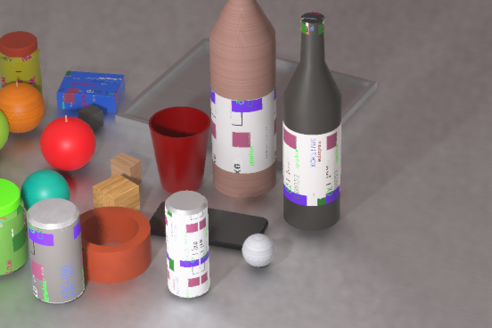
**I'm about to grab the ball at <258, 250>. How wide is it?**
Roughly 4 centimetres.

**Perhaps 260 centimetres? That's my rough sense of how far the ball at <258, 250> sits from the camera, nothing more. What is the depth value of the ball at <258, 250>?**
Roughly 247 centimetres.

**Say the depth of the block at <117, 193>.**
Roughly 257 centimetres.

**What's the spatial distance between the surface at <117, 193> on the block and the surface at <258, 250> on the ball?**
Roughly 22 centimetres.

